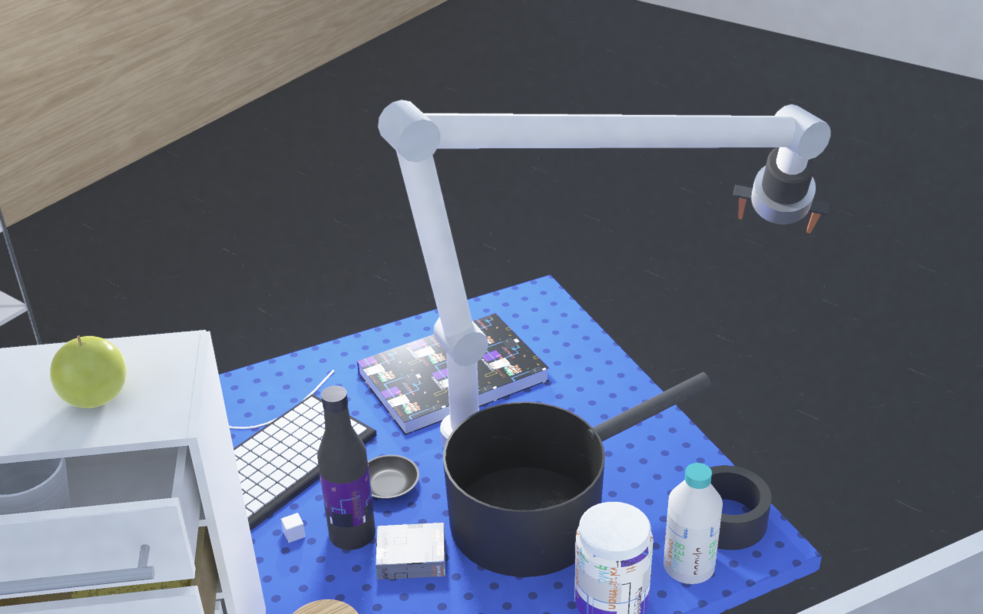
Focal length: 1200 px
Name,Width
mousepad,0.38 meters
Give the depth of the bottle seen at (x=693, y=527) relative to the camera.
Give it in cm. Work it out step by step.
Actual span: about 6.1 cm
Endpoints: (667, 520), (719, 526)
Span in the image = sqrt((719 - 667)^2 + (526 - 520)^2) = 52 px
Distance from the camera = focal length * actual span / span in the image = 1200 * 6.1 / 52 = 140.8 cm
